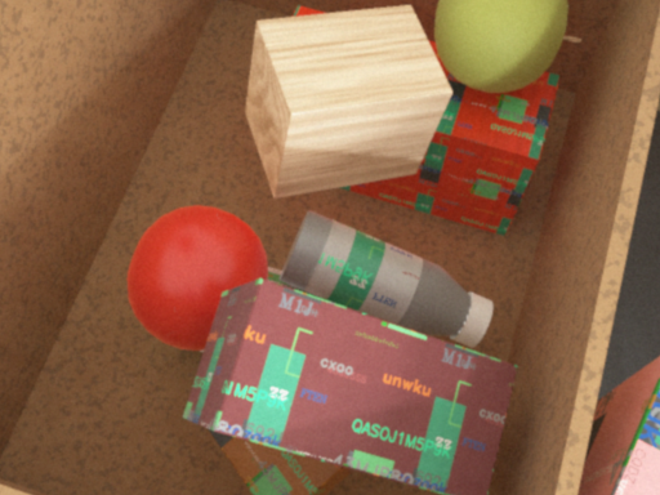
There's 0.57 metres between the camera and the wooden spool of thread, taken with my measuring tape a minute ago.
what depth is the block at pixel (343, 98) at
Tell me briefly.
Depth: 0.386 metres.

